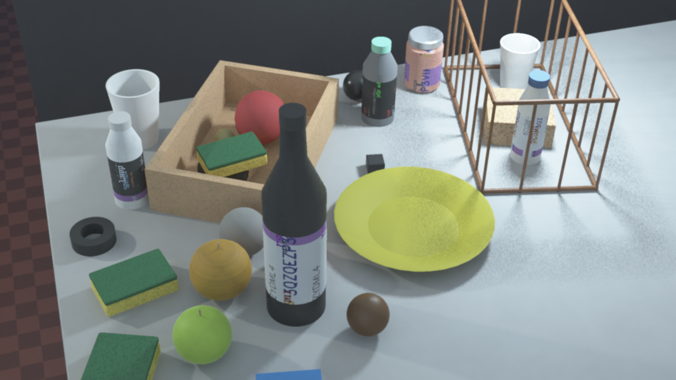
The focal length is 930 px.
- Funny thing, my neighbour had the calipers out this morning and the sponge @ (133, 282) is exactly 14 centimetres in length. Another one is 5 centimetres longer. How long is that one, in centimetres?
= 19
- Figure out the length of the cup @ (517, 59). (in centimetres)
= 13
